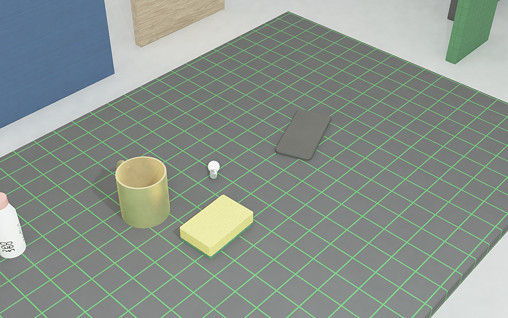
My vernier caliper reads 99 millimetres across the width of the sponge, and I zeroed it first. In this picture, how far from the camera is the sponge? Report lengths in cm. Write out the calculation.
Actual span = 9.9 cm, as given
Endpoints: (203, 209), (231, 242)
Span in the image = √((231 - 203)² + (242 - 209)²) = 43 px
Focal length ≈ 670 px
Distance = focal length × actual span / span in the image = 670 × 9.9 / 43 = 154.3 cm
